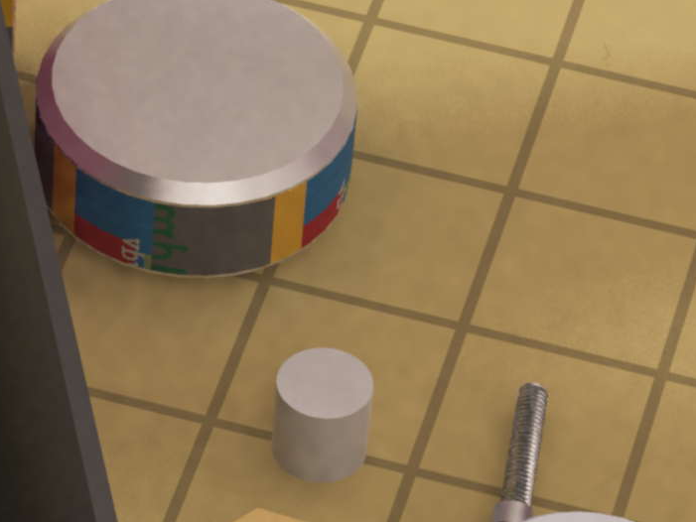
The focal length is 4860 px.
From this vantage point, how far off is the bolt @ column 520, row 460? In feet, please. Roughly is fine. 4
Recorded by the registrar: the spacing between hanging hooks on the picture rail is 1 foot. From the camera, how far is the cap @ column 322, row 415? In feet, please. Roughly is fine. 4
